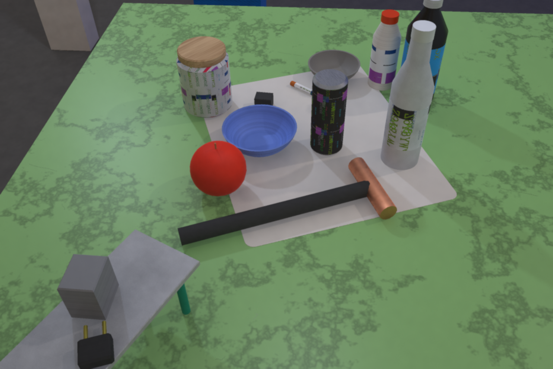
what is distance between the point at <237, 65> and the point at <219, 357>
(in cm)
62.6 cm

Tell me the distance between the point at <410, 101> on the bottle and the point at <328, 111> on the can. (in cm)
12.2 cm

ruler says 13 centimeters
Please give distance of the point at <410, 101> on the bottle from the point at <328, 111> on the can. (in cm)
13 cm

